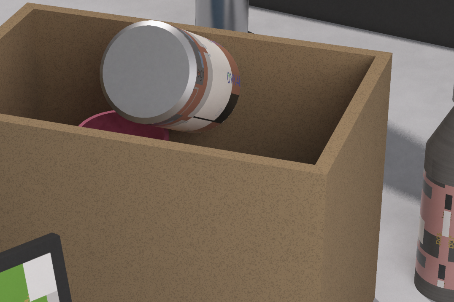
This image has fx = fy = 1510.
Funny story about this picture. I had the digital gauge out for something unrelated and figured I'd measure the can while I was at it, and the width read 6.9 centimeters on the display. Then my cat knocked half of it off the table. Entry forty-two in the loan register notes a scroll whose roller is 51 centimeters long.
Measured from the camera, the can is 103.3 centimeters away.
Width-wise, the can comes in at 6.9 centimeters.
